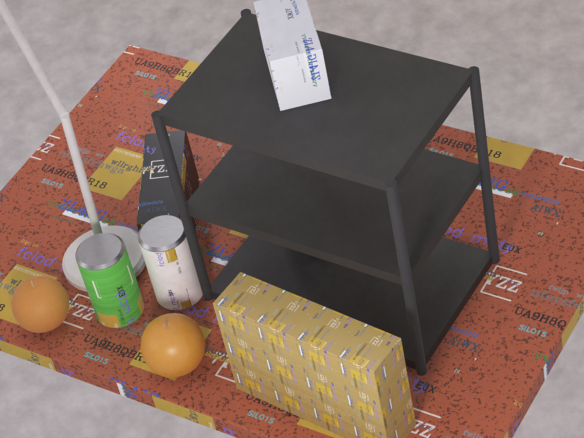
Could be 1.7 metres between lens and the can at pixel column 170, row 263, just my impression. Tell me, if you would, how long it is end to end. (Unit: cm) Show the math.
Distance from the camera: about 227.0 cm
Edge pixels: (155, 217), (182, 309)
Size in the image = sqrt((182 - 155)^2 + (309 - 217)^2) = 96 px
Focal length: about 1730 px
Physical size = distance from the camera * size in the image / focal length = 227.0 * 96 / 1730 = 12.6 cm
